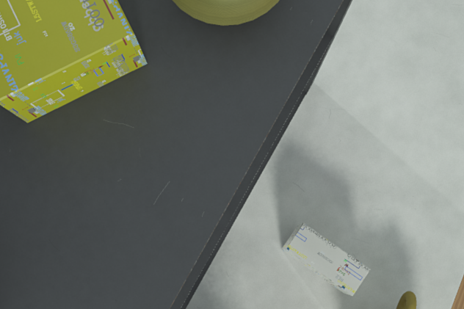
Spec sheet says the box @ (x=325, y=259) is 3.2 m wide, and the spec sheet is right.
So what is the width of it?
I think there's been a mix-up: it looks like 3.2 cm, not 3.2 m.
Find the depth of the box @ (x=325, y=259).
101 cm from the camera.
